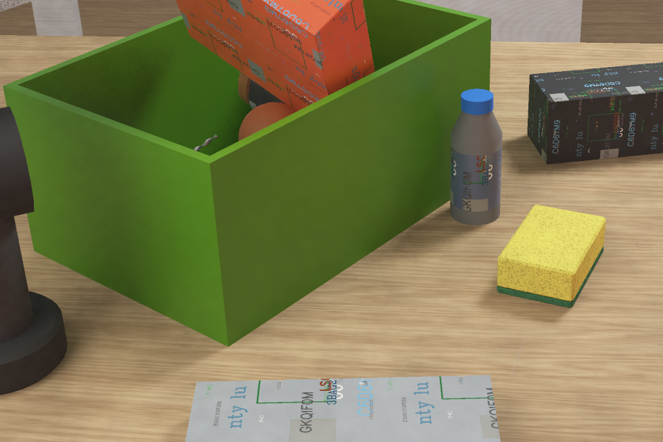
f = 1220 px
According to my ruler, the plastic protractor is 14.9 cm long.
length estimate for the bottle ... 13 cm.
